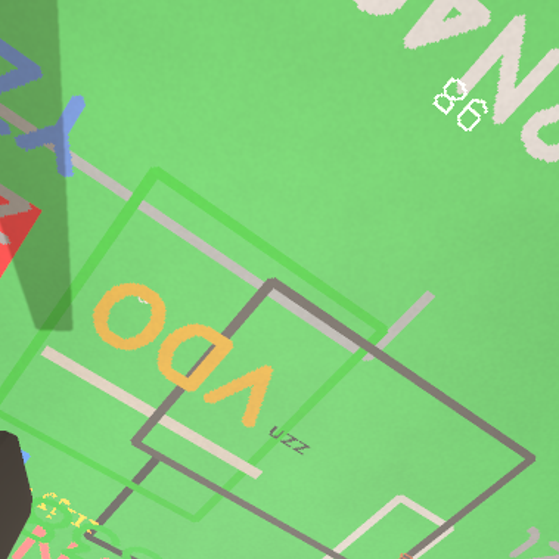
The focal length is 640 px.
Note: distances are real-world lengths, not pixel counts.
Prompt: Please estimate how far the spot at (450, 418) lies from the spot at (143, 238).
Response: 0.059 meters.

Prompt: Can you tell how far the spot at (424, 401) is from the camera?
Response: 0.106 meters.

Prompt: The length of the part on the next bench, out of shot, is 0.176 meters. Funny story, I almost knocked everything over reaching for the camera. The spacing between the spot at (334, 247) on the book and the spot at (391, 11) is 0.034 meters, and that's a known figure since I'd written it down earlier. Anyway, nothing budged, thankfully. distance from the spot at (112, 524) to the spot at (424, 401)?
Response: 0.066 meters.

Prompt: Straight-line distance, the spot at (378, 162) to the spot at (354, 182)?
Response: 0.004 meters.

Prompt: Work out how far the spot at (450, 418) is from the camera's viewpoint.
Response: 0.109 meters.

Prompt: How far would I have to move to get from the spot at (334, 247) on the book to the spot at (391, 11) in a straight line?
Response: 0.034 meters.

